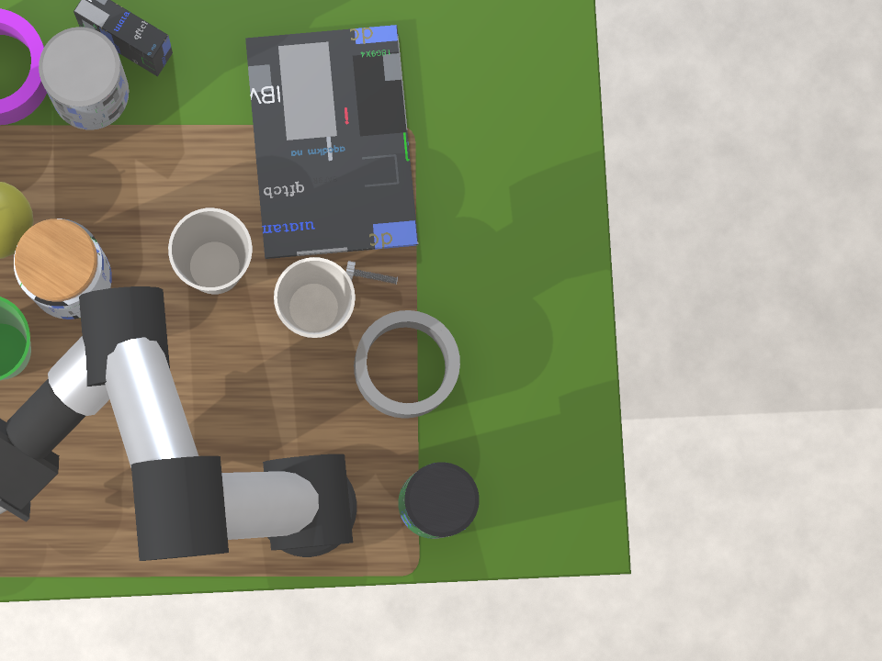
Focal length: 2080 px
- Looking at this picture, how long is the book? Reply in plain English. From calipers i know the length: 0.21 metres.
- 0.21 metres, going by the figure you gave.
